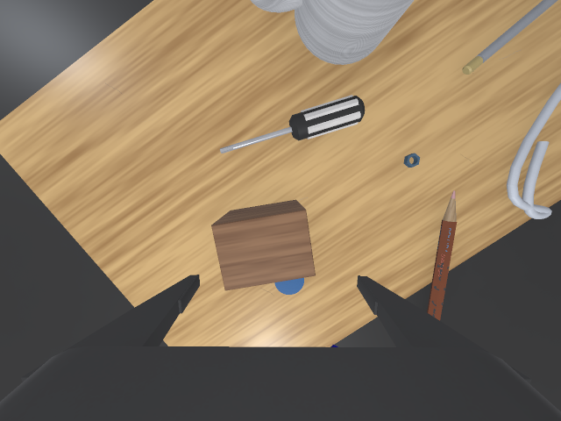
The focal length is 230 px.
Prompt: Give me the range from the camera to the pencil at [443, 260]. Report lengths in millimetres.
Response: 187 mm

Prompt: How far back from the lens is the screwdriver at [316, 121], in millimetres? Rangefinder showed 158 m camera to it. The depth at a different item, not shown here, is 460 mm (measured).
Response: About 158 mm, going by the photo. Is 158 m a typo?

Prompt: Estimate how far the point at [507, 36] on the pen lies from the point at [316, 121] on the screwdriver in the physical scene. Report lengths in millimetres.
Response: 155 mm

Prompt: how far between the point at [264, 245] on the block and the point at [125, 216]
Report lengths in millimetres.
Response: 127 mm

